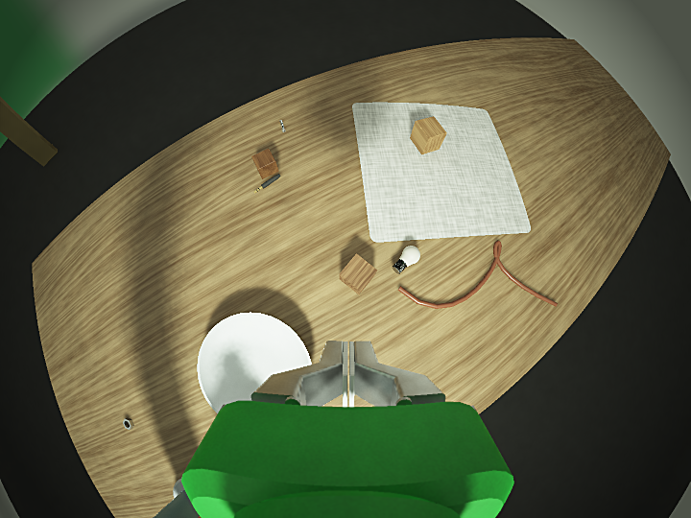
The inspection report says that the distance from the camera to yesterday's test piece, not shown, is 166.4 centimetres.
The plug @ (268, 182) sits 37.8 centimetres from the camera.
